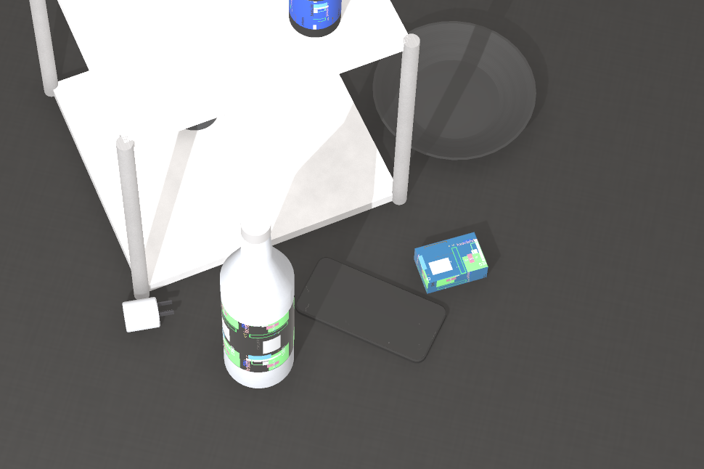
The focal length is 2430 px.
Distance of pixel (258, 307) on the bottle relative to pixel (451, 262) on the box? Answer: 1 ft.
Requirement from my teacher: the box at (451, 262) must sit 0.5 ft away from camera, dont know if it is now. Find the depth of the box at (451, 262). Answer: 8.8 ft.
